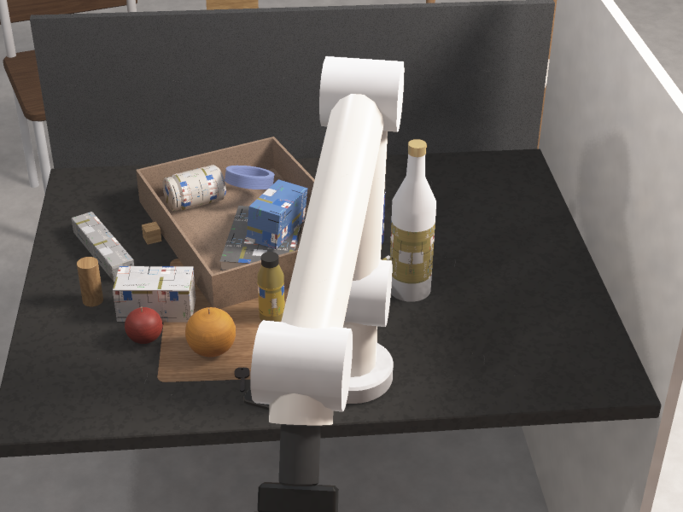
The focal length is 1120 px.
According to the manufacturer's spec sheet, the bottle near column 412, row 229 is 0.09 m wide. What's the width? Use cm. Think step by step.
Physical size: about 9.0 cm (given)
So the width is 9.0 cm.
